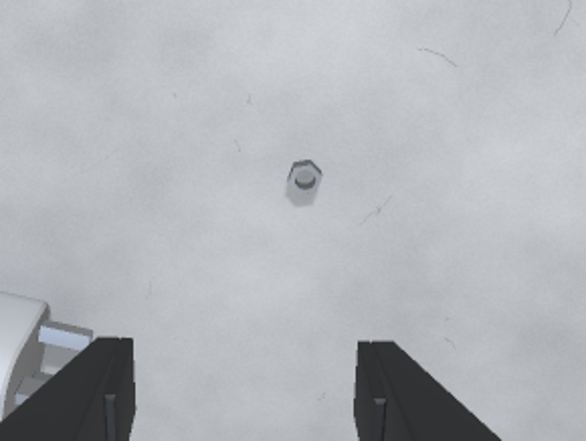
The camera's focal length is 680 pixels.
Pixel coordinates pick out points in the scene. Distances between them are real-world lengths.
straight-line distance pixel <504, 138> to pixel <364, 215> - 5 cm
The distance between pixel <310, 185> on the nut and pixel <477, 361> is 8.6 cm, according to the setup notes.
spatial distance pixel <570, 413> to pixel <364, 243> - 9.6 cm
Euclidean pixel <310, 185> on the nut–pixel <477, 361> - 8.6 cm
